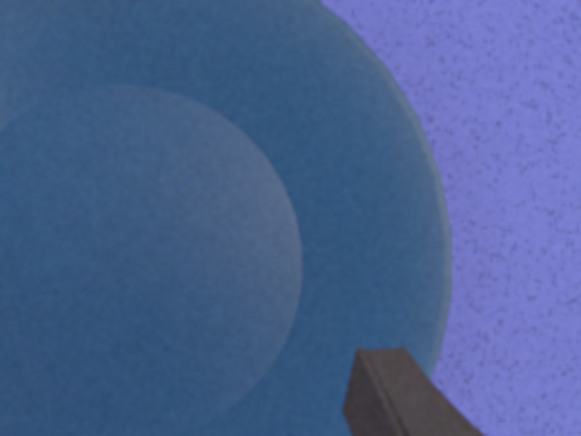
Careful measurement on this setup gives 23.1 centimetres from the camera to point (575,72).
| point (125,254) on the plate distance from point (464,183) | 9.3 centimetres |
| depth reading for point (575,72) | 23.1 centimetres |
